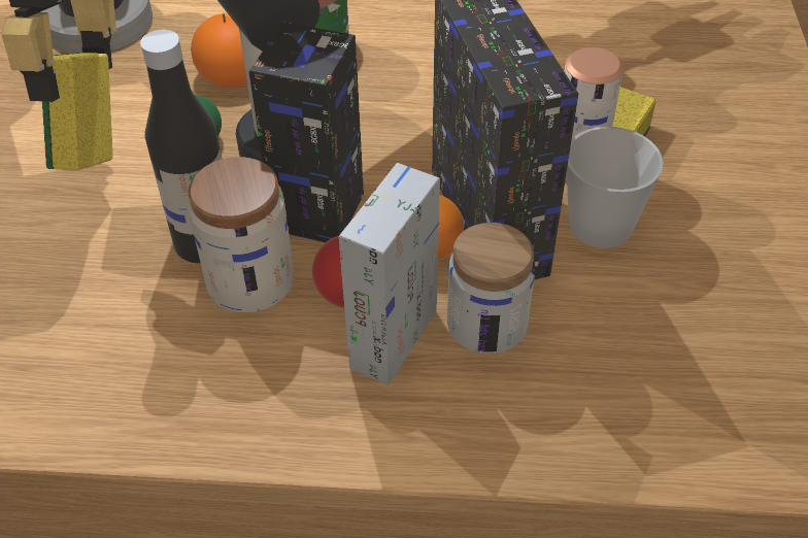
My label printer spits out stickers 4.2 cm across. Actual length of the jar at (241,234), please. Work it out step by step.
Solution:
Depth: about 84.6 cm
Opposite edges: (226, 158), (257, 310)
Size in the image = sqrt((257 - 226)^2 + (310 - 158)^2) = 155 px
Focal length: about 980 px
True size = depth * size in the image / focal length = 84.6 * 155 / 980 = 13.4 cm
